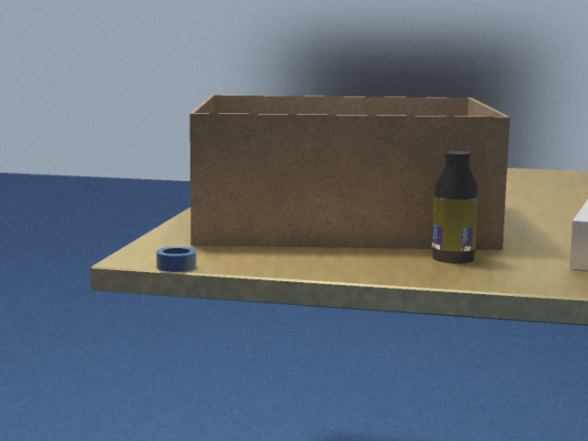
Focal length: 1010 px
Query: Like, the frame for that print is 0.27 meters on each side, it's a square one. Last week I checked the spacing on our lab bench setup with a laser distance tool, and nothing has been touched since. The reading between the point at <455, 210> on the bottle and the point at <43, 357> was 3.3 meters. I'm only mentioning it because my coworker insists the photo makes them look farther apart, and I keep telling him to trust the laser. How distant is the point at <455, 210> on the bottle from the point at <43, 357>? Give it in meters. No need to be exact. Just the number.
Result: 3.3
